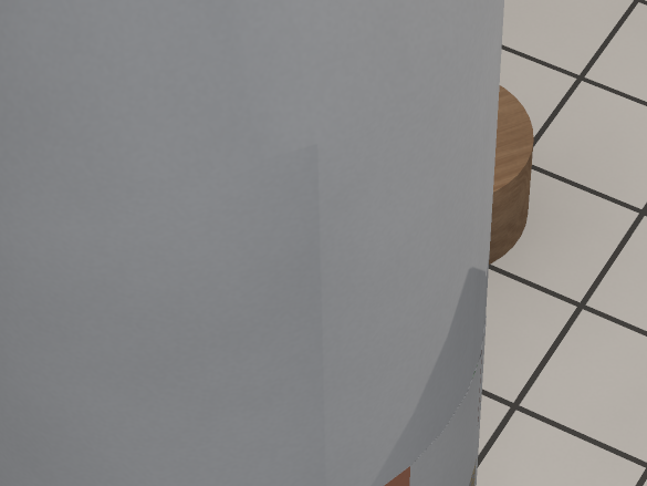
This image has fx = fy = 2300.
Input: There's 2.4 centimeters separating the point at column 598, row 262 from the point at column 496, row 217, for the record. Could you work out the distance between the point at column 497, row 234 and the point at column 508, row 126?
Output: Approximately 2 centimeters.
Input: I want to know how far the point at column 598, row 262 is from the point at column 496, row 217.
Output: 2.4 centimeters.
